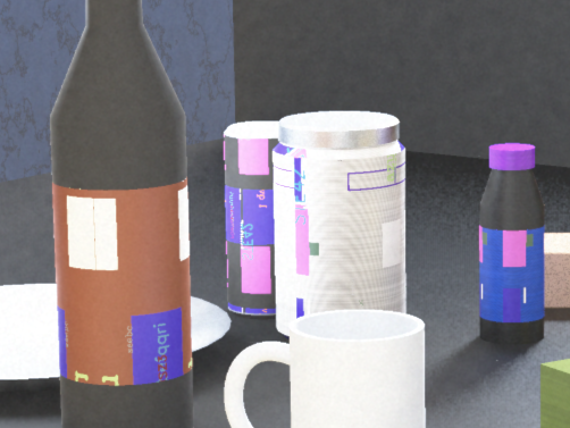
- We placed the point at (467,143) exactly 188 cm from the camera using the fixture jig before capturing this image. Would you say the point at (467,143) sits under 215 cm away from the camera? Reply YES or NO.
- YES
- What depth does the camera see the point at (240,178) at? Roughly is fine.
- 129 cm
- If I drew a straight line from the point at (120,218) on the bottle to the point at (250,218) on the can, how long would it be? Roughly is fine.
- 28 cm
